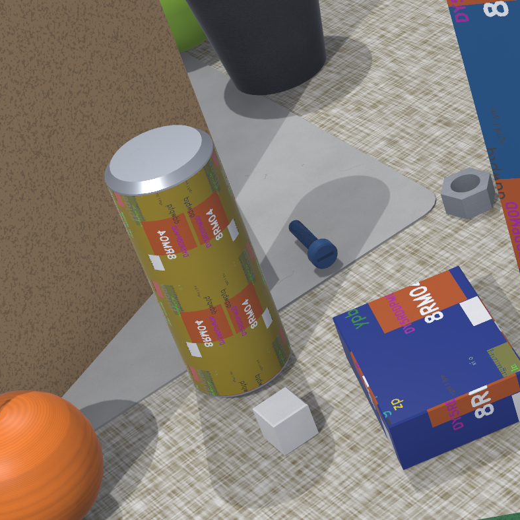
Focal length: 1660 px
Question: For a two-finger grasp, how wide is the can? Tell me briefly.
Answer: Measured across, the can comes to 2 in.

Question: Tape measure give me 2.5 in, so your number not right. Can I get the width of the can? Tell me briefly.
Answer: Width-wise, the can comes in at 2.5 in.

